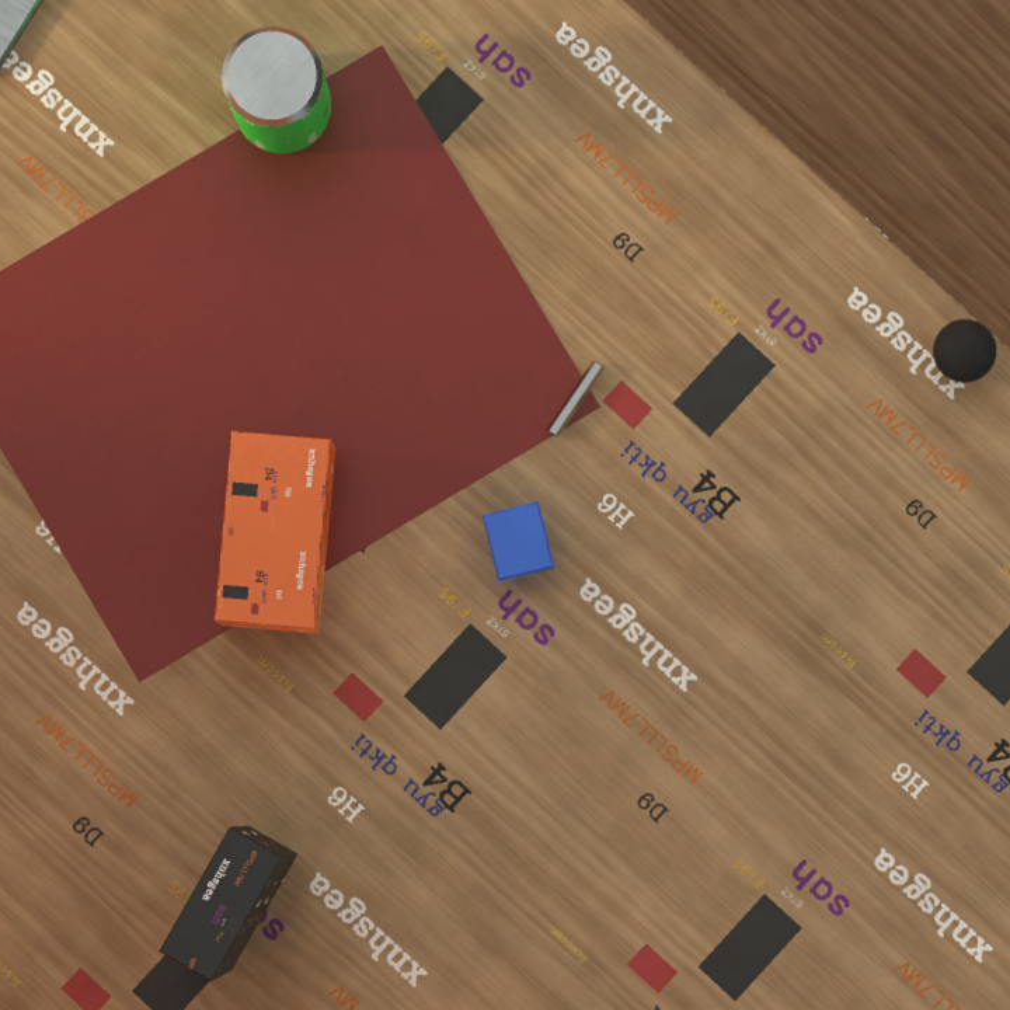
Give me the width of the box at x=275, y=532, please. 0.07 meters
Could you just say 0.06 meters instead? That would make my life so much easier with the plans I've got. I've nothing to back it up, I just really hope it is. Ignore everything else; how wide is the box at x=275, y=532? 0.07 meters
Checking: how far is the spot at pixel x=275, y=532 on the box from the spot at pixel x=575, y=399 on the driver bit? 0.23 meters
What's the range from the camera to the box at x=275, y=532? 2.8 meters
